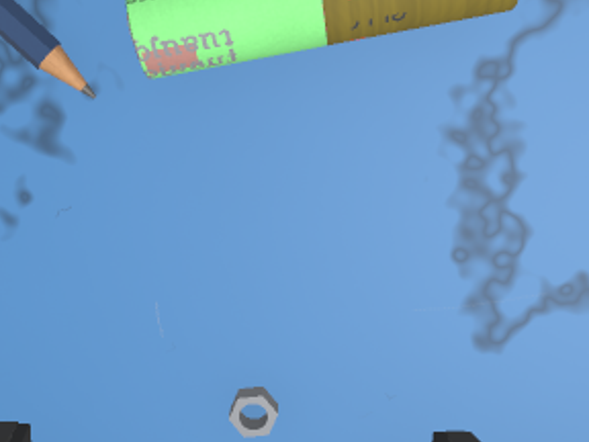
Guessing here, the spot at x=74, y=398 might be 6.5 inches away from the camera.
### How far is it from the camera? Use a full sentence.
The camera is separated from the spot at x=74, y=398 by 7.6 inches.

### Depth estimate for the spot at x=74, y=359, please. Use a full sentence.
The distance between the lens and the spot at x=74, y=359 is 7.5 inches.

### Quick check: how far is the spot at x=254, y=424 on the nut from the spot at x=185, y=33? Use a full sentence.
Measured point to point, the spot at x=254, y=424 on the nut and the spot at x=185, y=33 are 3.6 inches apart.

